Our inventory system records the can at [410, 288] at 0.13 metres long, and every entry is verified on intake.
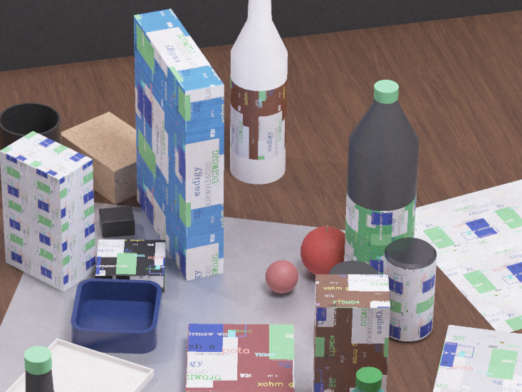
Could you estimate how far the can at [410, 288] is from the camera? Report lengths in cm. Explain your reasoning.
True size = 13.0 cm (your figure)
Edge pixels: (409, 237), (409, 342)
Apparent size = 342 - 237 = 105 px
Focal length ≈ 2660 px
Distance = focal length * true size / apparent size = 2660 * 13.0 / 105 = 329.3 cm
